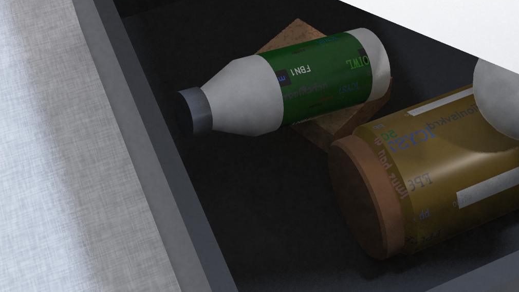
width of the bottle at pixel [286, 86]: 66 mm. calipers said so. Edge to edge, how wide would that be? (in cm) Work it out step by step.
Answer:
Physical size = 6.6 cm (your figure)
There's nothing to calculate: the width is 6.6 cm.
